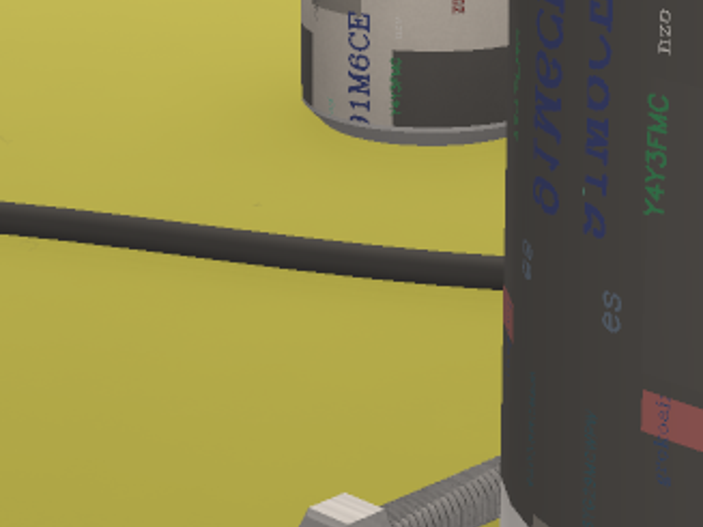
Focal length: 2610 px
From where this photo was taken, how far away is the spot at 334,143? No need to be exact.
around 53 cm

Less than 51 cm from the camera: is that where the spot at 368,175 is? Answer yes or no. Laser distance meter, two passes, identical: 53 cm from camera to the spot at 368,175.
no

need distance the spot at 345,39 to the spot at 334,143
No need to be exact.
around 2 cm

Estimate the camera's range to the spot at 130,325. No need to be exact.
around 45 cm

